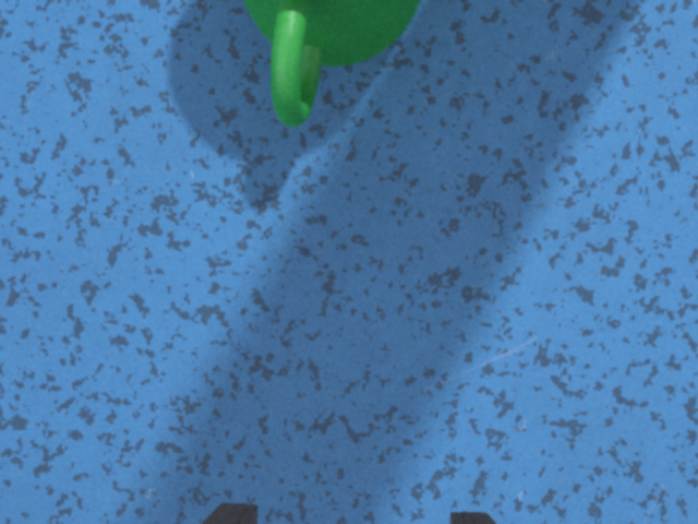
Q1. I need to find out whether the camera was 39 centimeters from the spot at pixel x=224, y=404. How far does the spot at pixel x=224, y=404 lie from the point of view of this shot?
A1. ~31 centimeters

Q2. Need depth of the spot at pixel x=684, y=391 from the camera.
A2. ~30 centimeters

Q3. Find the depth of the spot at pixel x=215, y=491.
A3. ~31 centimeters

